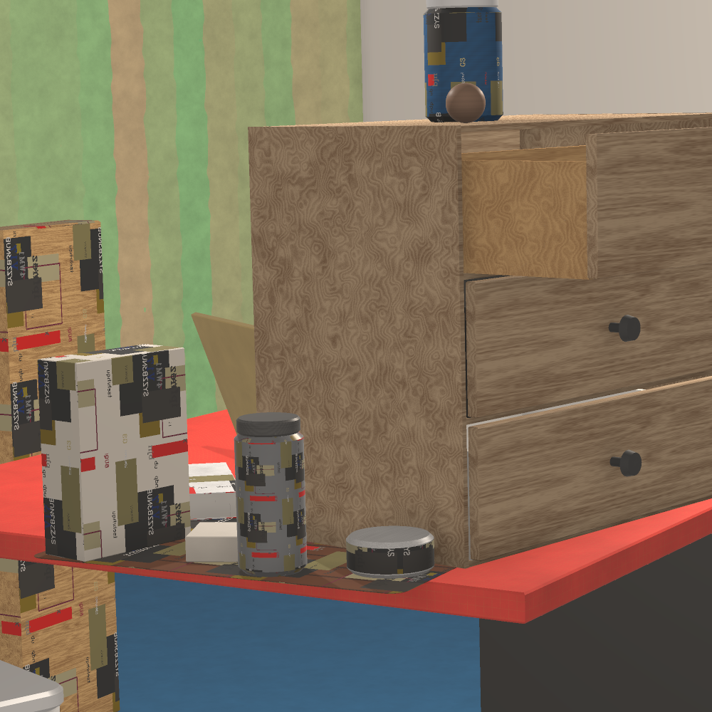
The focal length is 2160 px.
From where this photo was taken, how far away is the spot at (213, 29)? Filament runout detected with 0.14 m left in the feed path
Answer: About 6.22 m.
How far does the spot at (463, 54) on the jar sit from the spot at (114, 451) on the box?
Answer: About 0.54 m.
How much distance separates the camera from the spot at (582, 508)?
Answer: About 2.2 m.
